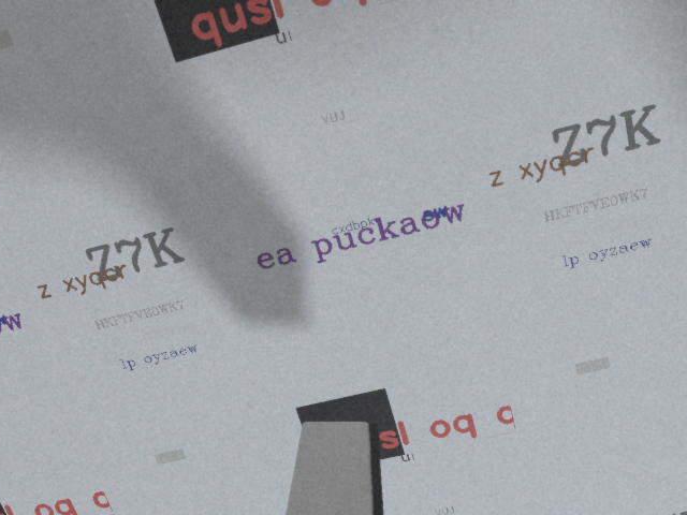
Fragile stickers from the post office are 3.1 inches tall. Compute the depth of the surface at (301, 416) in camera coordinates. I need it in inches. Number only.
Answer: 5.4
